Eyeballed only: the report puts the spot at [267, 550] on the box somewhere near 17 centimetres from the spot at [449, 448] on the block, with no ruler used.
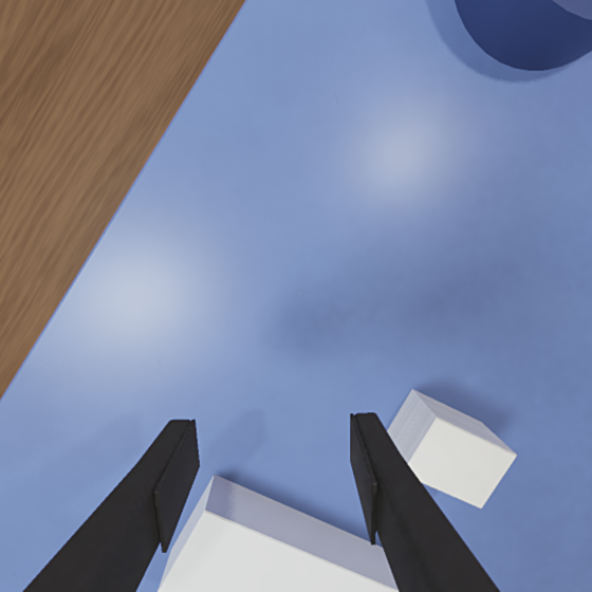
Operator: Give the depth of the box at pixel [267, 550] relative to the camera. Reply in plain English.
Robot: The depth of the box at pixel [267, 550] is 21.8 centimetres.
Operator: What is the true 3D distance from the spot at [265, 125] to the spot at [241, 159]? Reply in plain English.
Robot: Measured point to point, the spot at [265, 125] and the spot at [241, 159] are 2.5 centimetres apart.
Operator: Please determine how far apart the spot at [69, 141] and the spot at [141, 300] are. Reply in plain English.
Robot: The straight-line distance between the spot at [69, 141] and the spot at [141, 300] is 74.8 centimetres.
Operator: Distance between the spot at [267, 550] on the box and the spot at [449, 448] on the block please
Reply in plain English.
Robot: The distance from the spot at [267, 550] on the box to the spot at [449, 448] on the block is 13.3 centimetres.
